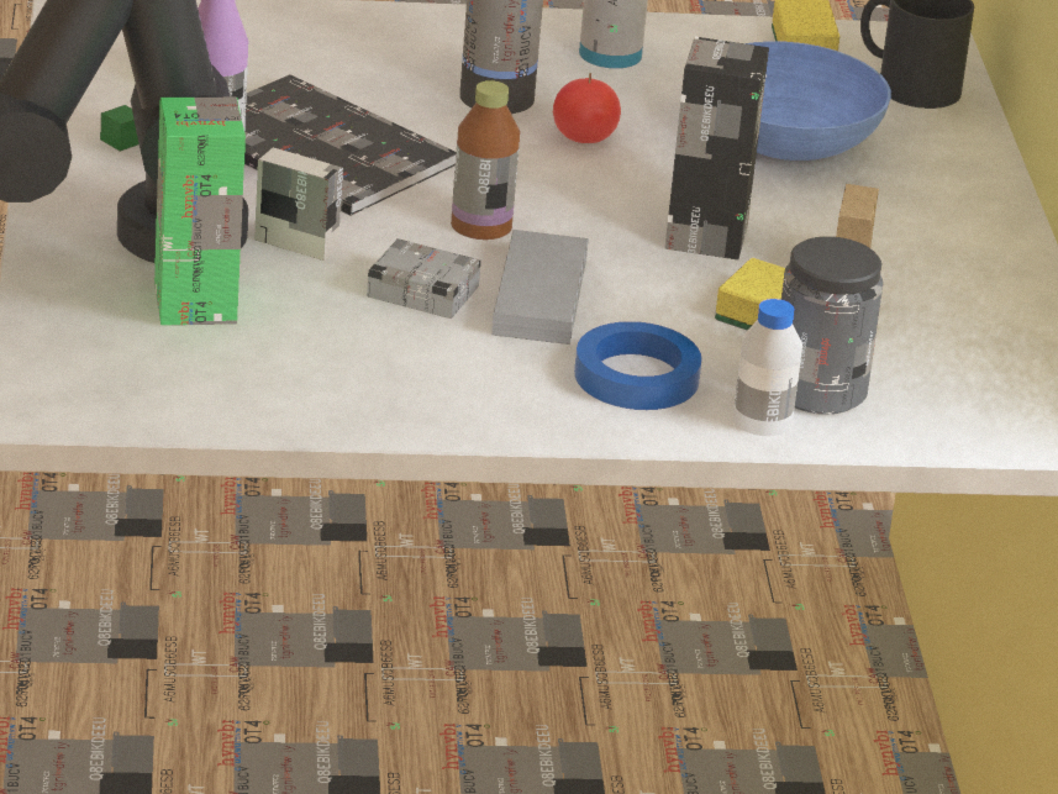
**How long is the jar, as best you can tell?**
around 0.5 ft

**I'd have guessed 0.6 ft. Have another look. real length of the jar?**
around 0.5 ft

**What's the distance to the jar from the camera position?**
around 10 ft

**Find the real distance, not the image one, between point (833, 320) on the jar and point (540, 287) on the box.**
around 1 ft

